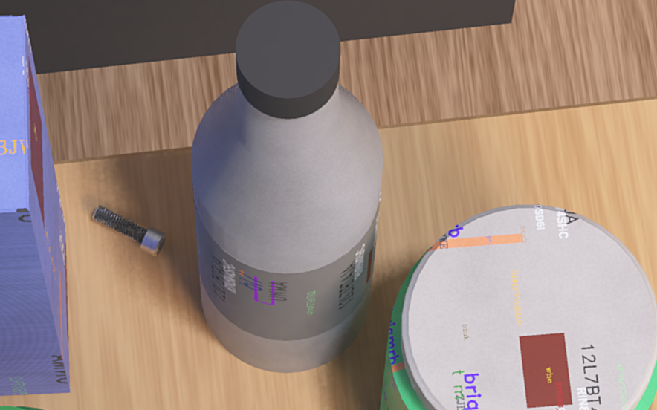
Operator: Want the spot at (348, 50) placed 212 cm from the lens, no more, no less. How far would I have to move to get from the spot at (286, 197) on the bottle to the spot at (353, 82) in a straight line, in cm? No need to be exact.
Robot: 87 cm
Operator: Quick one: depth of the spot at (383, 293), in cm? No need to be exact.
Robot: 114 cm
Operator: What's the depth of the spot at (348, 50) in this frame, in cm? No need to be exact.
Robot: 186 cm
